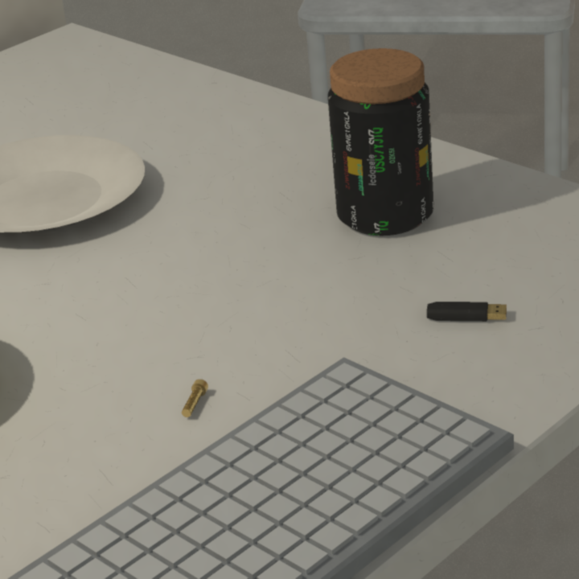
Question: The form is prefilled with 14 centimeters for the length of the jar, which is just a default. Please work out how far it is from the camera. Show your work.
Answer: Real size: about 13.0 cm
Edges: (376, 48), (384, 234)
Size in the image = sqrt((384 - 376)^2 + (234 - 48)^2) = 186 px
Focal length: about 1560 px
Distance = focal length * real size / size in the image = 1560 * 13.0 / 186 = 109.0 cm
